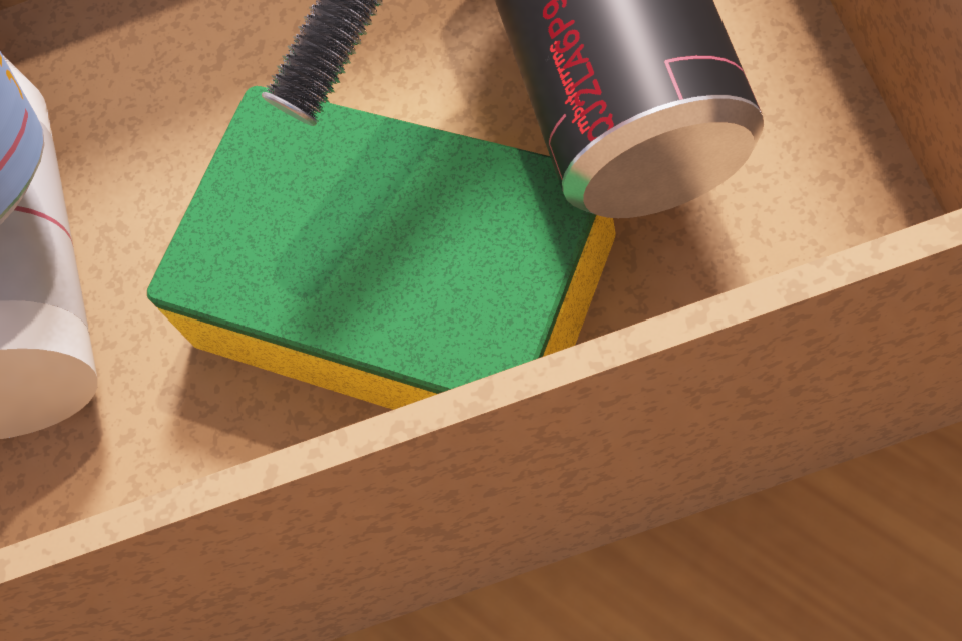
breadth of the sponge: 8 centimetres.
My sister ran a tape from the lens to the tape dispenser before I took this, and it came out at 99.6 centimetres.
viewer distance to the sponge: 36.3 centimetres.
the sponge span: 11.7 centimetres.
